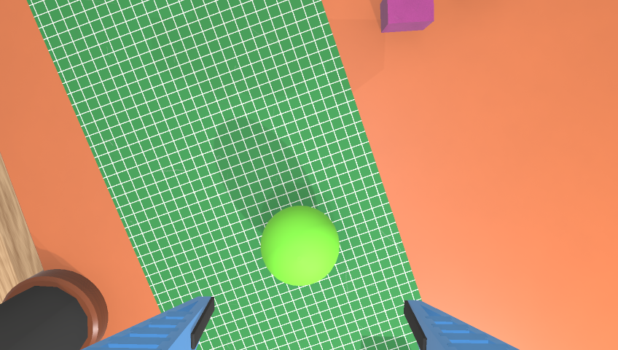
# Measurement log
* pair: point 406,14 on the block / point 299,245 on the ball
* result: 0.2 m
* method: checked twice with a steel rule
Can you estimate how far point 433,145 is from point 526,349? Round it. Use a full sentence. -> Measured point to point, point 526,349 and point 433,145 are 0.22 m apart.
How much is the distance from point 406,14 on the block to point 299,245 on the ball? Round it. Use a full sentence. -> As the crow flies, point 406,14 on the block to point 299,245 on the ball is 0.2 m.
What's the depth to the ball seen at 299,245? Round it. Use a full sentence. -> The ball seen at 299,245 is at a depth of 0.28 m.
